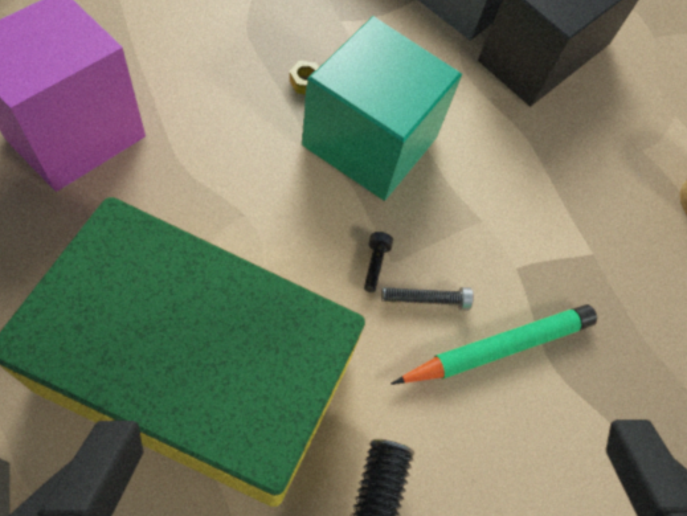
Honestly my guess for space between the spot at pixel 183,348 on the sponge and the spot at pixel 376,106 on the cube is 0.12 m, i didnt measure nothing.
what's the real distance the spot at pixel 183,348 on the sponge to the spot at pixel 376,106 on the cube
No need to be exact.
I get 0.11 m.

